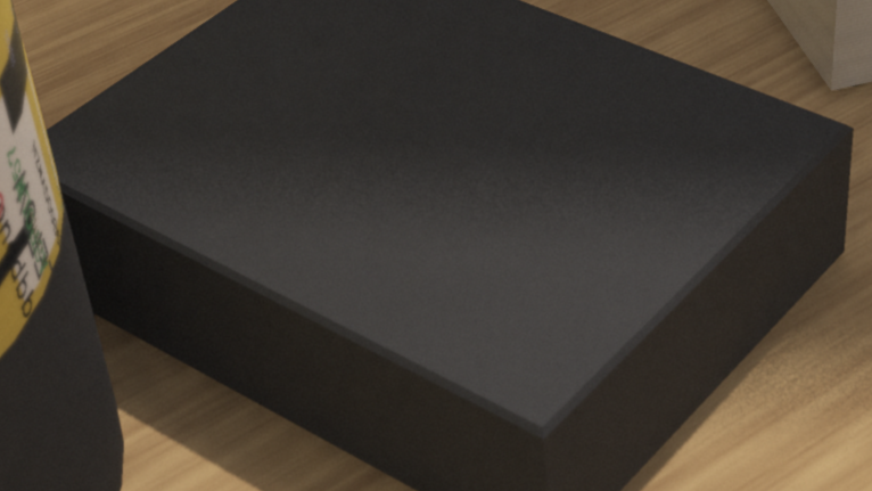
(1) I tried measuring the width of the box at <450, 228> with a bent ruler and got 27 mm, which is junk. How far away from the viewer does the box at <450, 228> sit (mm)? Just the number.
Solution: 252
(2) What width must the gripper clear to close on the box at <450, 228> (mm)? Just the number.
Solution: 95
